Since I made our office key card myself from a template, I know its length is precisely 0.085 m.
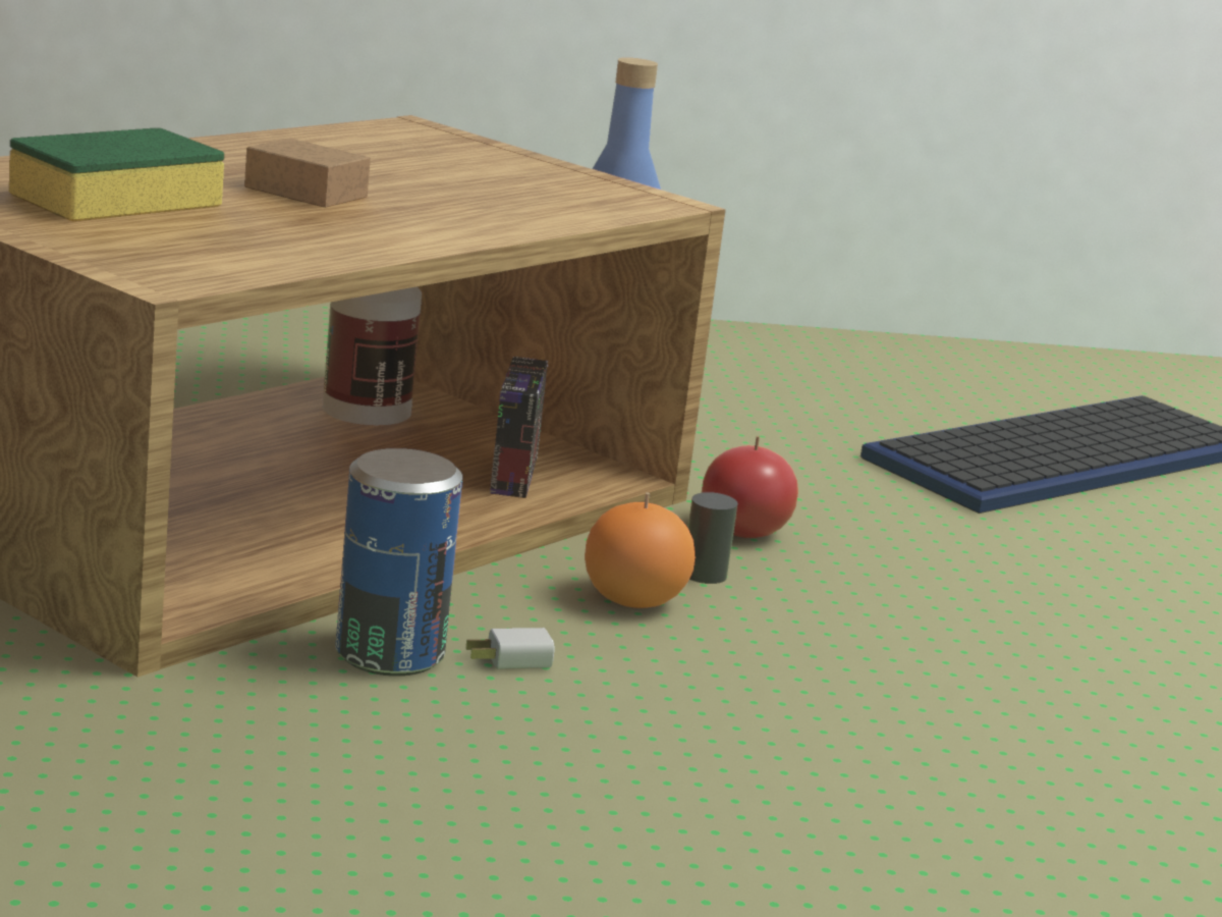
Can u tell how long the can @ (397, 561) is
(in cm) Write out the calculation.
Depth: about 129.8 cm
Edge pixels: (387, 674), (408, 450)
Apparent size = sqrt((408 - 387)^2 + (674 - 450)^2) = 225 px
Focal length: about 2200 px
True size = depth * apparent size / focal length = 129.8 * 225 / 2200 = 13.3 cm
